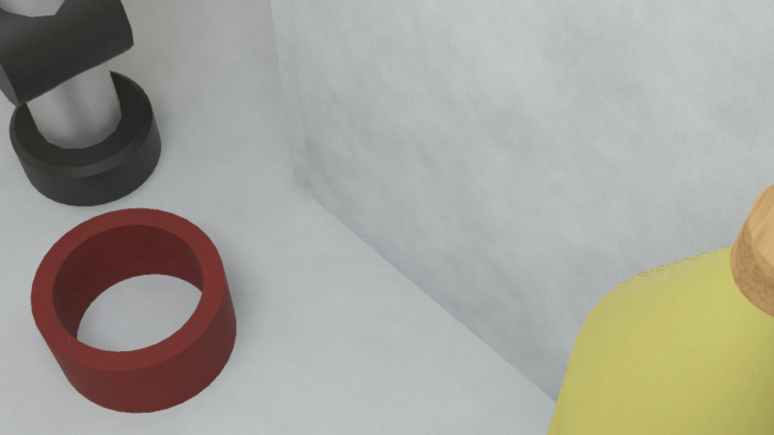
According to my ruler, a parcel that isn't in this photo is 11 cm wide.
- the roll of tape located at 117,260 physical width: 10 cm.
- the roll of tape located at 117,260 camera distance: 58 cm.
